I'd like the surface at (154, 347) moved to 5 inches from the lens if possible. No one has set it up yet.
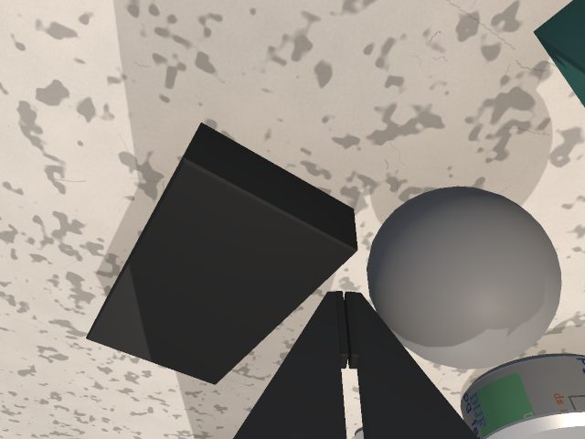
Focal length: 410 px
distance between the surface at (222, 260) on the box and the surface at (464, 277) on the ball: 3 inches
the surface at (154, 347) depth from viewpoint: 7 inches
